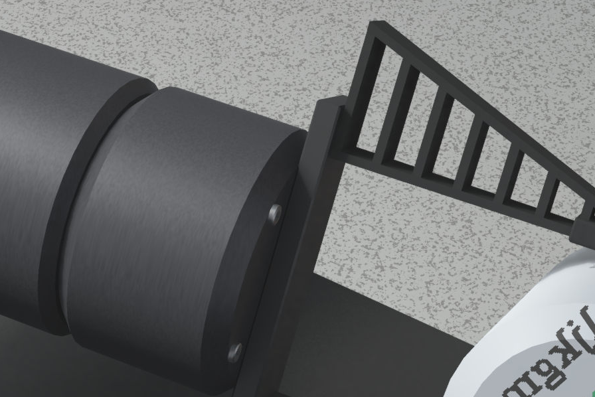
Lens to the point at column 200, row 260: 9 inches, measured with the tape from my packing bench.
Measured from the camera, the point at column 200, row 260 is 9 inches away.
